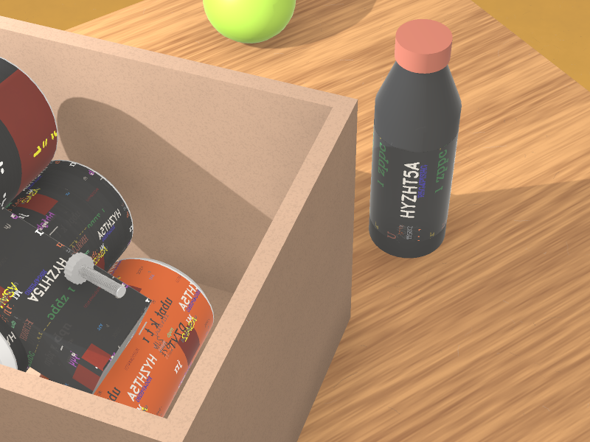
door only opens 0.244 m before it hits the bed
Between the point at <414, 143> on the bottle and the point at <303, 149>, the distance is 0.086 m.
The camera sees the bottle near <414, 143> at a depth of 0.591 m.
